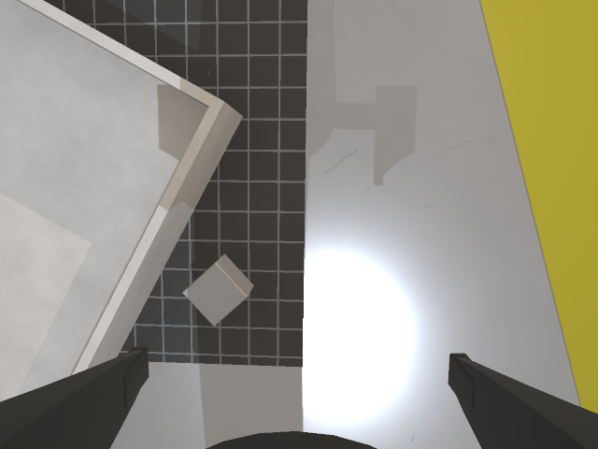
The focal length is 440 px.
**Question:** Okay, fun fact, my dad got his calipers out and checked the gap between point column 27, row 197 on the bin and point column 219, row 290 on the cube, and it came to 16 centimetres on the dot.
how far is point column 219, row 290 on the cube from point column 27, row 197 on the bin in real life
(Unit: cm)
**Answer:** 16 cm.

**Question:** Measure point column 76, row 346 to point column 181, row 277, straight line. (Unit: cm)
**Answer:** About 9.8 cm.

